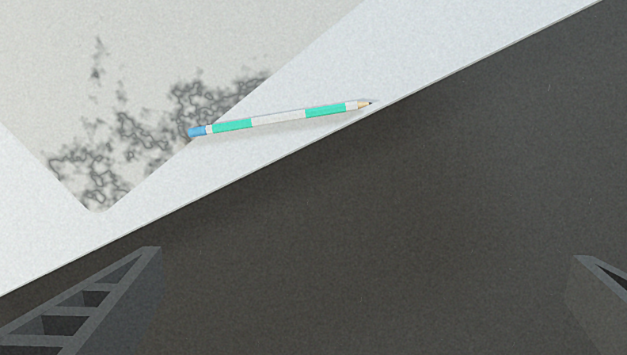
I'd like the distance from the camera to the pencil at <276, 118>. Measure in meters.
0.388
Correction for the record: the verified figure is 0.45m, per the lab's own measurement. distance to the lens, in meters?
0.45
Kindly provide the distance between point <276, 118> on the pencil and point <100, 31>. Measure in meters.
0.17
